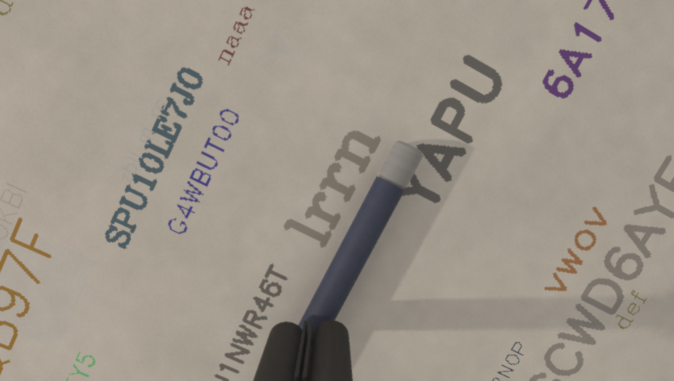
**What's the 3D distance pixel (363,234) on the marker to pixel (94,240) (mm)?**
Measured point to point, pixel (363,234) on the marker and pixel (94,240) are 98 mm apart.

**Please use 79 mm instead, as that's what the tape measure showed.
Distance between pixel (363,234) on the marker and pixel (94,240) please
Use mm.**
A straight line from pixel (363,234) on the marker to pixel (94,240) would be 79 mm long.

